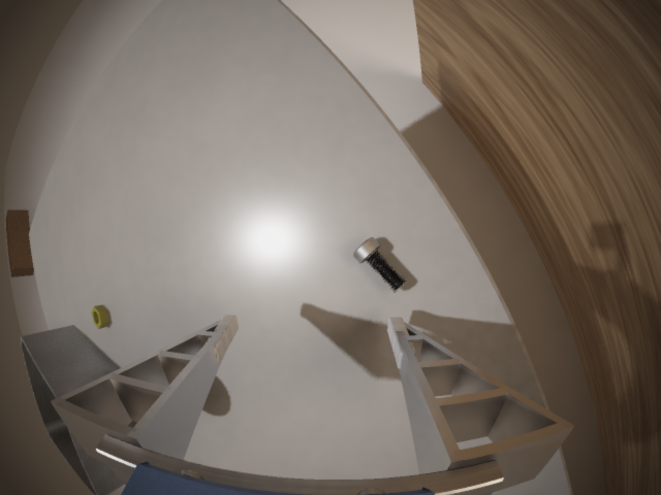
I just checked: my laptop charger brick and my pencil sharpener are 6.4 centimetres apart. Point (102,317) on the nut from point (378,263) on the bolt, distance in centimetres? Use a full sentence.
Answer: The straight-line distance between point (102,317) on the nut and point (378,263) on the bolt is 25.3 centimetres.
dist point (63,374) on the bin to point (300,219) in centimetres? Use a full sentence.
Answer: Going straight from point (63,374) on the bin to point (300,219) covers 26.3 centimetres.
